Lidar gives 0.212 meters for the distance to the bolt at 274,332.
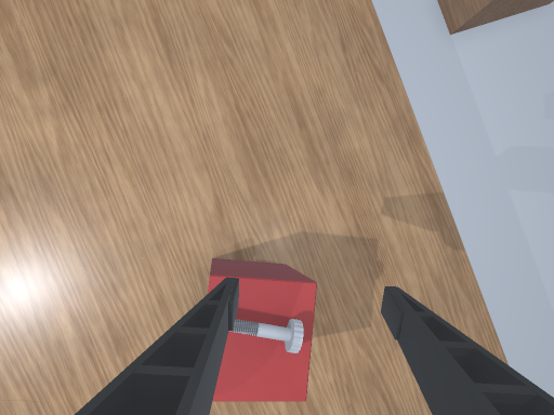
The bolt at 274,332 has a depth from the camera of 0.212 meters.
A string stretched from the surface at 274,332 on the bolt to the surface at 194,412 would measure 0.139 meters.
